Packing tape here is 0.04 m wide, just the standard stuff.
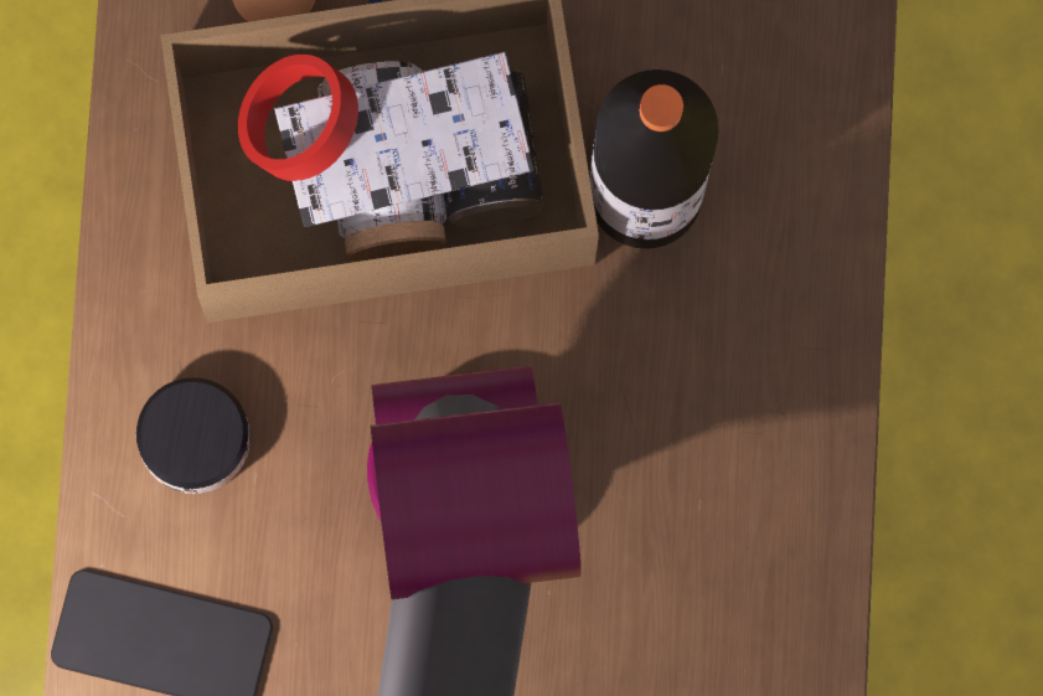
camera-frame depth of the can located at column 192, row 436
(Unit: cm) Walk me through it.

Actual size ≈ 8.7 cm
Edge pixels: (153, 395), (234, 476)
Apparent size = sqrt((234 - 153)^2 + (476 - 395)^2) = 115 px
Focal length ≈ 4340 px
Depth = focal length * actual size / apparent size = 4340 * 8.7 / 115 = 328.3 cm
